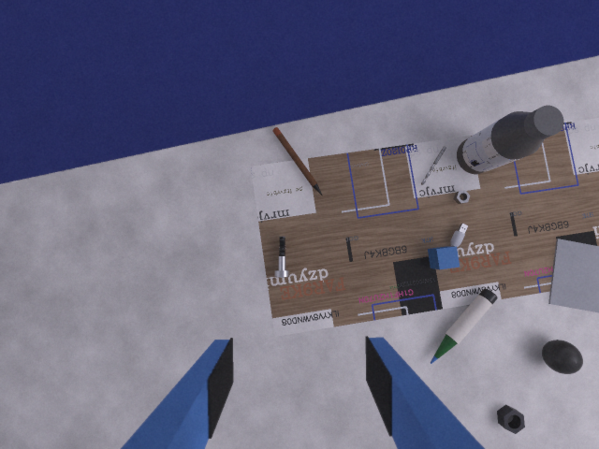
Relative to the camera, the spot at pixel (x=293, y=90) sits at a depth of 122.1 centimetres.
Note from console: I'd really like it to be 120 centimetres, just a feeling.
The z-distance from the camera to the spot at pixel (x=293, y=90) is 122.1 centimetres.
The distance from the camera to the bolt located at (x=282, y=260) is 39.8 centimetres.
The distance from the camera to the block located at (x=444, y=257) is 39.4 centimetres.
